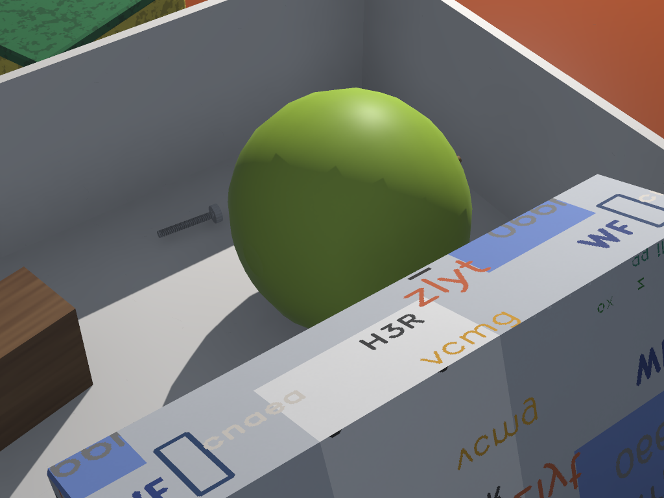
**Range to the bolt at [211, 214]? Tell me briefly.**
Approximately 0.416 m.

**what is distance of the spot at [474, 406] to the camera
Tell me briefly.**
It's 0.257 m away.

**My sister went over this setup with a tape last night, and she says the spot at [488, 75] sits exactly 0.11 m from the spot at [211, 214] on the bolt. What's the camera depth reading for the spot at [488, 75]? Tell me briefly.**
Depth: 0.375 m.

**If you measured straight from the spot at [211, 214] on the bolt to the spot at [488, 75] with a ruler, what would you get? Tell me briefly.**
0.11 m

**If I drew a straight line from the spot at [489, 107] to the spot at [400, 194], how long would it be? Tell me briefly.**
0.089 m

